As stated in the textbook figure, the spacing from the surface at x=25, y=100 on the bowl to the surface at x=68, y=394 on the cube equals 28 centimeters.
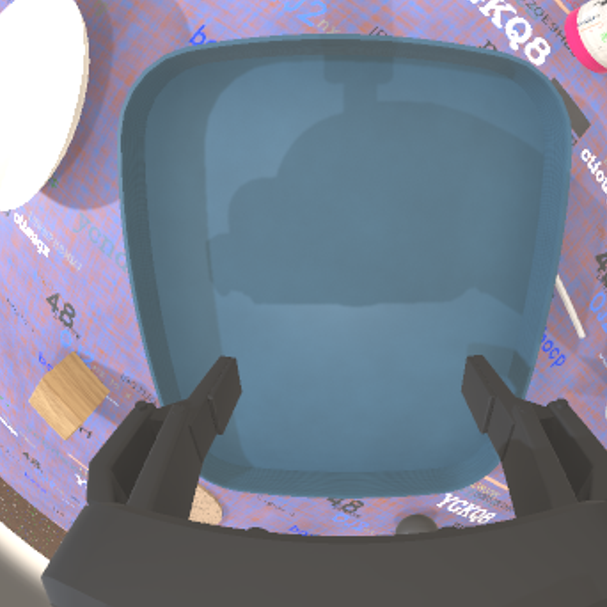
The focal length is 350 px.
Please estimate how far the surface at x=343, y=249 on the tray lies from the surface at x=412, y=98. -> Straight line: 11.6 centimeters.
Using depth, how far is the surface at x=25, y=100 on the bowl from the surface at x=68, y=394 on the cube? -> According to the information above, 28 centimeters.
